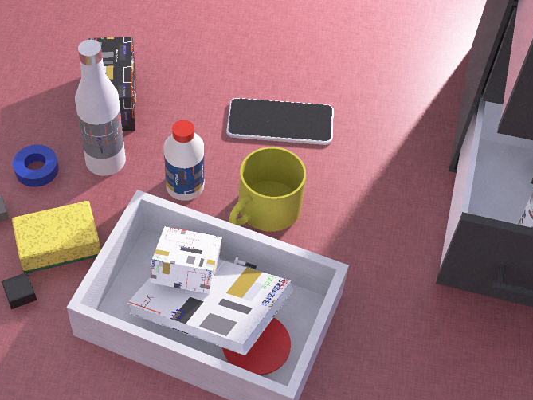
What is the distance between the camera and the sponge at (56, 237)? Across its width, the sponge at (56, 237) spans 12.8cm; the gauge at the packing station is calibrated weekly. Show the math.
Physical size ≈ 12.8 cm (as stated)
Edges: (17, 246), (95, 227)
Apparent size = √((95 − 17)² + (246 − 227)²) = 80 px
Focal length ≈ 910 px
Depth = focal length × physical size / apparent size = 910 × 12.8 / 80 = 145.6 cm
